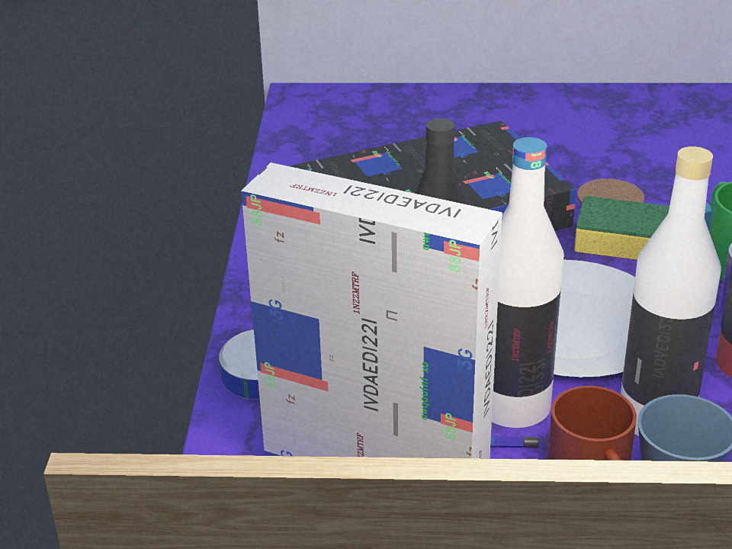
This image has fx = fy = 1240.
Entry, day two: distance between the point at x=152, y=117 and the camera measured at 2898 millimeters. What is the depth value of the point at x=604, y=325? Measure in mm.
1211 millimeters from the camera.
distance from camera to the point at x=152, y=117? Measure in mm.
It's 2898 millimeters away.
